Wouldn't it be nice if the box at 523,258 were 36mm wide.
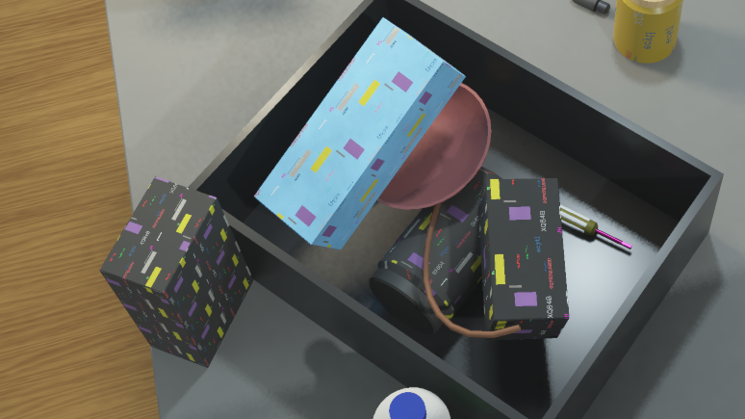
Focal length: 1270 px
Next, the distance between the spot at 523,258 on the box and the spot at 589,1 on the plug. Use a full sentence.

The segment joining the spot at 523,258 on the box and the spot at 589,1 on the plug has a length of 402mm.

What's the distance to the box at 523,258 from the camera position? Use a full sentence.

The box at 523,258 has a depth from the camera of 1101mm.

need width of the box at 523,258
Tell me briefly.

The true width of the box at 523,258 is 72mm.

